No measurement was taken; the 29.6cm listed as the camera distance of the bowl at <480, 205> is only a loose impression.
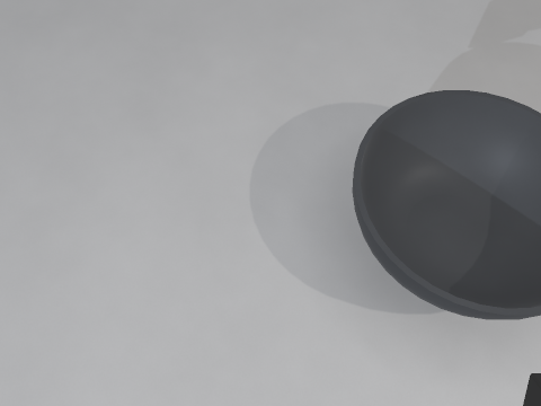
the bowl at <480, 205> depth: 30.6cm
